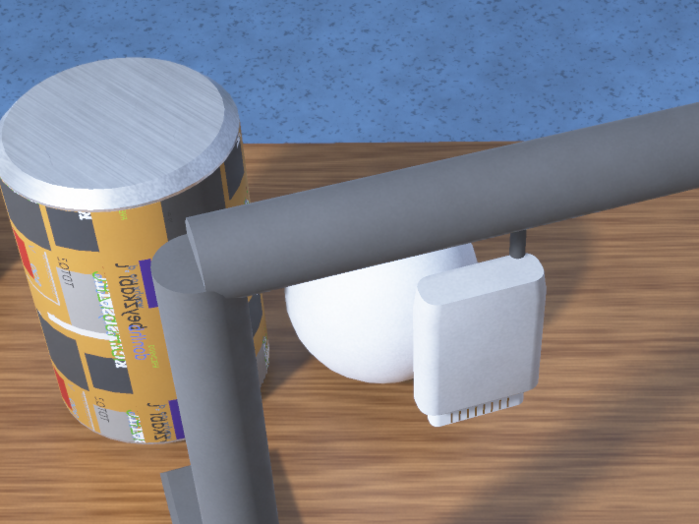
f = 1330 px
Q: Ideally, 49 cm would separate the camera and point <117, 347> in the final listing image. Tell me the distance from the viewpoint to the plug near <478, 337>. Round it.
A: Approximately 29 cm.
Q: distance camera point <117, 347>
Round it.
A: Approximately 41 cm.
